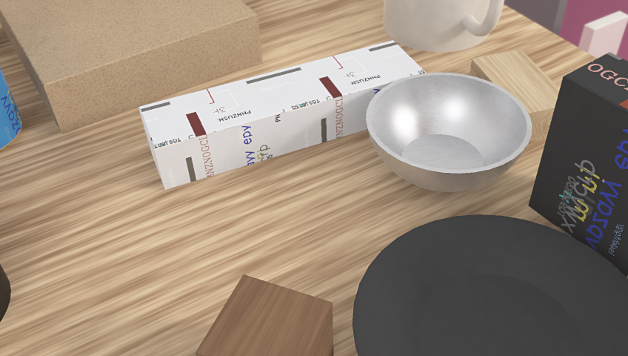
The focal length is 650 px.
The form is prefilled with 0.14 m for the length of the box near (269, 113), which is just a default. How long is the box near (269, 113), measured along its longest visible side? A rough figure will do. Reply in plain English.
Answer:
That's around 0.16 m.
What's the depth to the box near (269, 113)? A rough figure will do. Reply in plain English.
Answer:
I'd say 0.41 m.
